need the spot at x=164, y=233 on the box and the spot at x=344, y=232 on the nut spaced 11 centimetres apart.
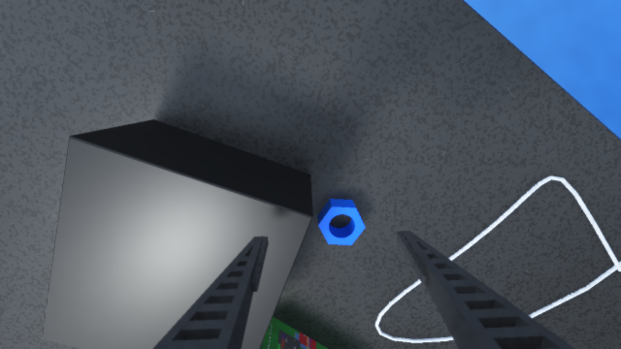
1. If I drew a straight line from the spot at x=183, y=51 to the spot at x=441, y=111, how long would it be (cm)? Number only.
19.3
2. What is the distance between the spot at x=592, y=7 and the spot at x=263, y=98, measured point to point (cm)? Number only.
111.8
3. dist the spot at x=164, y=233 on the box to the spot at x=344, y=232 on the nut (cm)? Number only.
13.5
